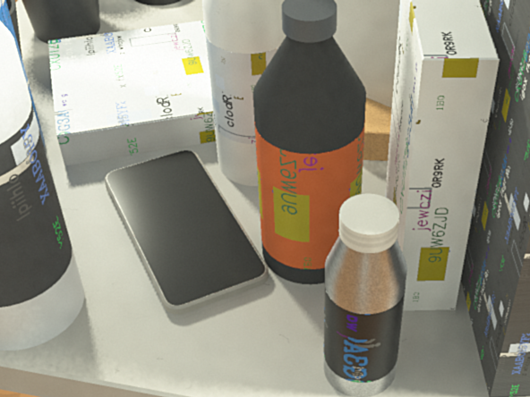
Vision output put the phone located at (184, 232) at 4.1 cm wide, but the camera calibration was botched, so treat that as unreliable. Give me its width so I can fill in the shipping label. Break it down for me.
Depth ≈ 58.5 cm
Edge pixels: (138, 251), (229, 207)
Apparent span = sqrt((229 - 138)^2 + (251 - 207)^2) = 101 px
Focal length ≈ 850 px
True span = depth * apparent span / focal length = 58.5 * 101 / 850 = 7.0 cm
